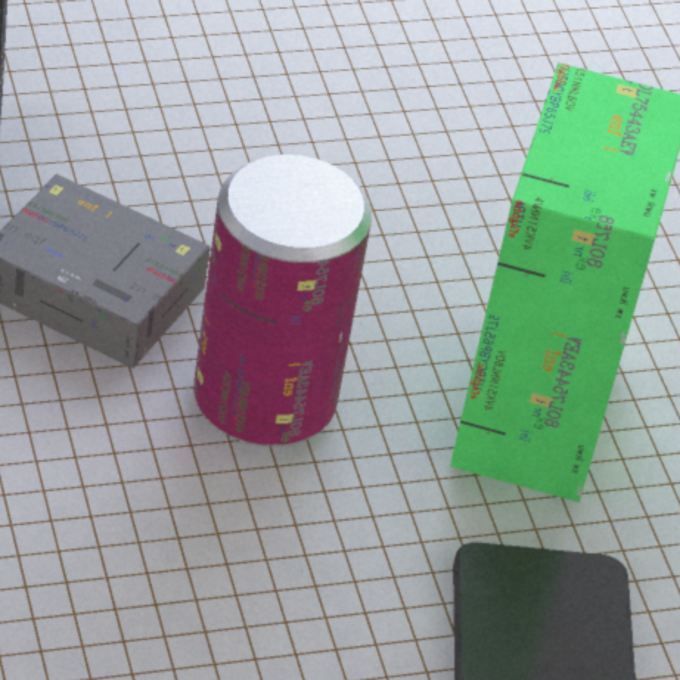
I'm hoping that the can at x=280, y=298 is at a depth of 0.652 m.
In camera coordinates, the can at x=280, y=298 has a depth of 1.192 m.
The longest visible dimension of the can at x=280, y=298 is 0.133 m.
